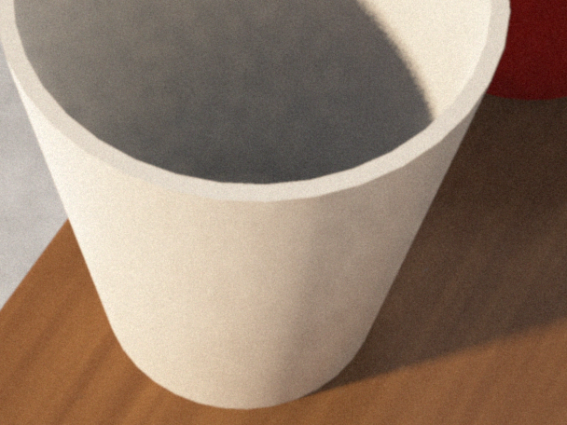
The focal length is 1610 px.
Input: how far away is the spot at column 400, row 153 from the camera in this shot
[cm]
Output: 24.6 cm
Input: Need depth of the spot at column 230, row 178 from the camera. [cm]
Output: 35.7 cm
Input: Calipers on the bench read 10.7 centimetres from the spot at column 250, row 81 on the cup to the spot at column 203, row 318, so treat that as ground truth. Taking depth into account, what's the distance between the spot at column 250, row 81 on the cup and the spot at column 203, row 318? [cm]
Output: 10.7 cm
